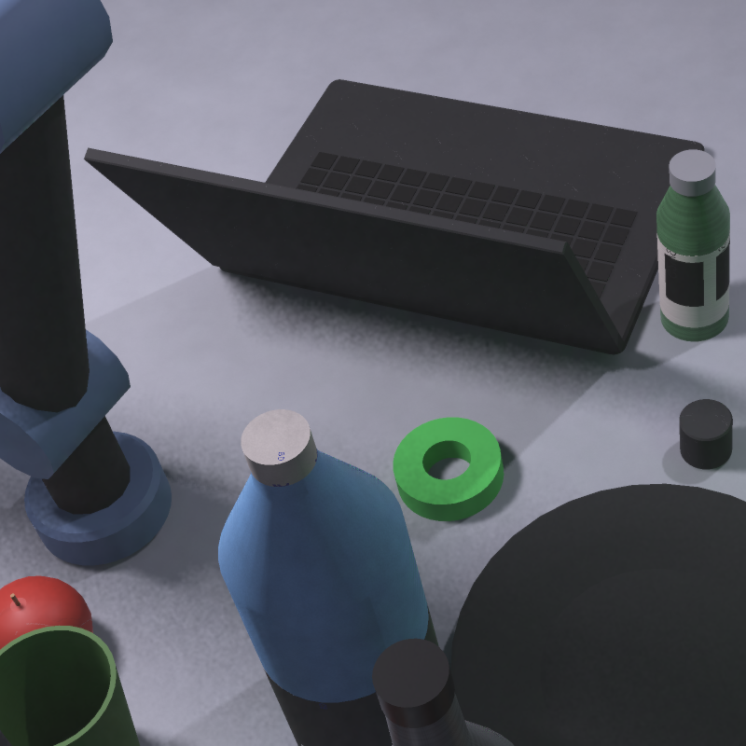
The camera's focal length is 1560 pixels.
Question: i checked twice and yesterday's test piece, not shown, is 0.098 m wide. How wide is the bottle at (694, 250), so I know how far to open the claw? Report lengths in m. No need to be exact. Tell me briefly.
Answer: I'd put it at 0.05 m.

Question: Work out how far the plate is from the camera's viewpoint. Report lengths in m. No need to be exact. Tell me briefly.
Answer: It's 0.95 m away.

